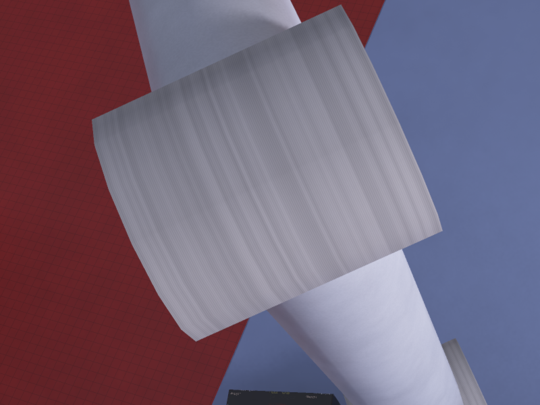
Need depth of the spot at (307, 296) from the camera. 42.1 cm
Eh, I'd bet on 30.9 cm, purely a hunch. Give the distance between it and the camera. 42.1 cm
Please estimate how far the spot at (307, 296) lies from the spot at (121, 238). 185.7 cm
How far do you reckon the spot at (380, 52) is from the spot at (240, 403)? 35.2 cm
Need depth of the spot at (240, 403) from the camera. 102.7 cm
